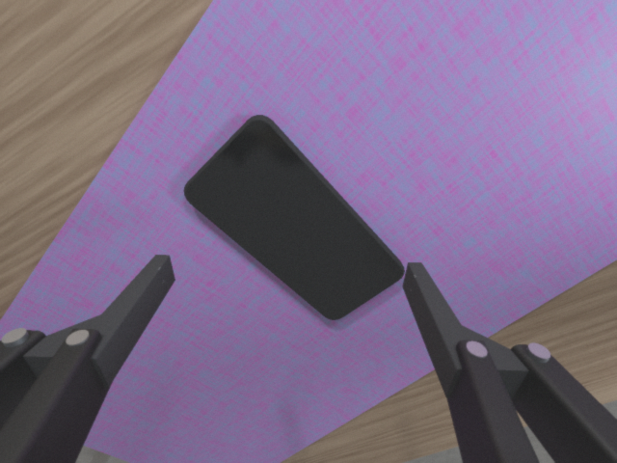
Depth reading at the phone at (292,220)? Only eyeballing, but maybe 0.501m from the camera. about 0.189m
